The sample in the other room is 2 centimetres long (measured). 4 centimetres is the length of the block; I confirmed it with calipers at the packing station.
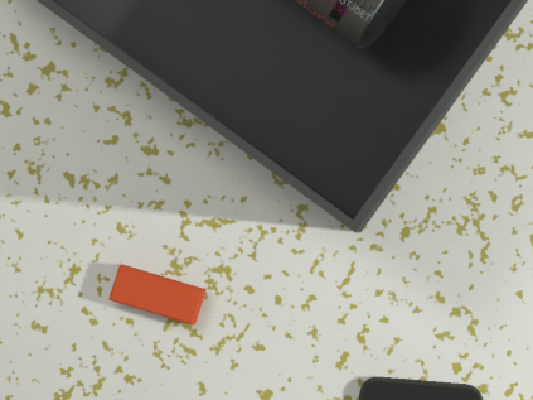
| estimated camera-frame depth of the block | 57 centimetres |
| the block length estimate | 4 centimetres |
